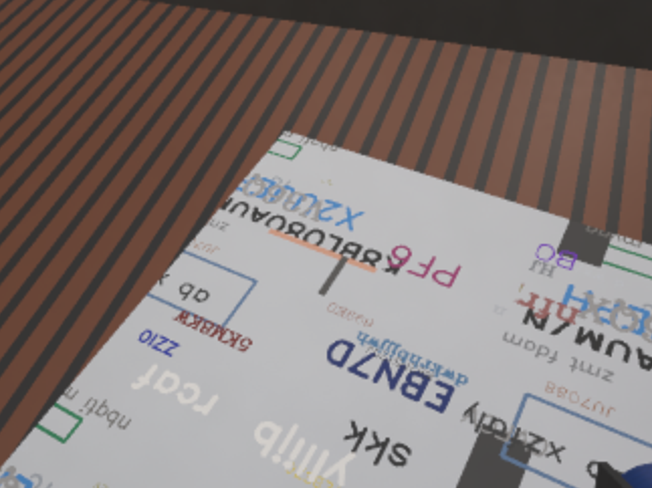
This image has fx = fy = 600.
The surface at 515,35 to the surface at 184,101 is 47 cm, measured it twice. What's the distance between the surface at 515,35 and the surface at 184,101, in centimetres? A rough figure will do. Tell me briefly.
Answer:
Using the given value, 47 cm.
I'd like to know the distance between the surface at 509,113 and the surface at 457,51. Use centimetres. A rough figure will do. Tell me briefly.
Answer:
7 cm
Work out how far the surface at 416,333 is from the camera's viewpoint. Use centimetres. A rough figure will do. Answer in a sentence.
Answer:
The depth is 26 cm.
